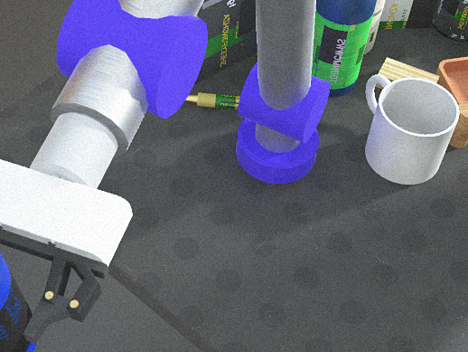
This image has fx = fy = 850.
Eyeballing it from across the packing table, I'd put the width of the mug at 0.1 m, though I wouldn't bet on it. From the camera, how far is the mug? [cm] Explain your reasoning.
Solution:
Actual size ≈ 8.6 cm
Edge pixels: (370, 127), (450, 134)
Size in the image = √((450 - 370)² + (134 - 127)²) = 80 px
Distance = focal length × actual size / size in the image = 850 × 8.6 / 80 = 91.4 cm
